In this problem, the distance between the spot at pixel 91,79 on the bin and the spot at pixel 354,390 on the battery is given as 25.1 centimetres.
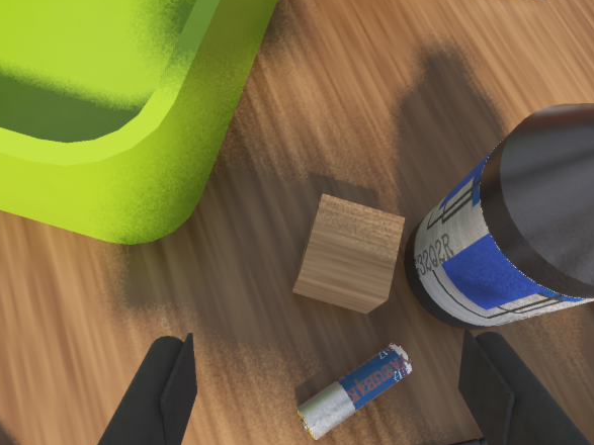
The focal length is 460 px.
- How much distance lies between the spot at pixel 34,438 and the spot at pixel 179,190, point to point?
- 14.5 centimetres
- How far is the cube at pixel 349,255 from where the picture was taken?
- 23.4 centimetres
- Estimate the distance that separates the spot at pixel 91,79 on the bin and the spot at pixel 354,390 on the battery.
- 25.1 centimetres
